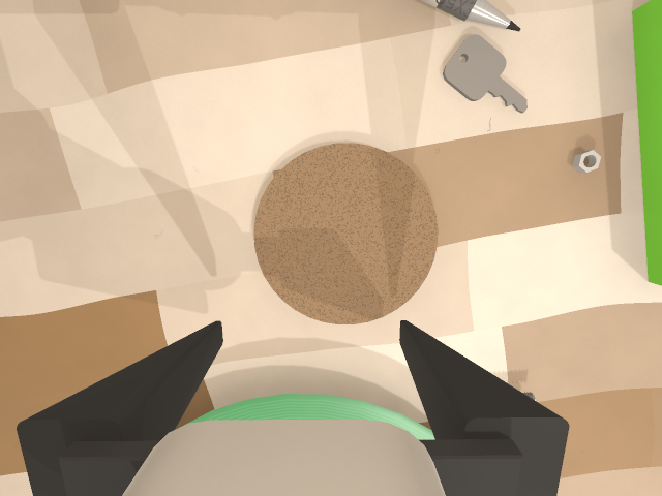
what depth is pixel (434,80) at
Around 15.7 cm.
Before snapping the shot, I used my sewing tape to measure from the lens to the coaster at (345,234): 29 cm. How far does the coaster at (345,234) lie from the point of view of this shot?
29 cm.
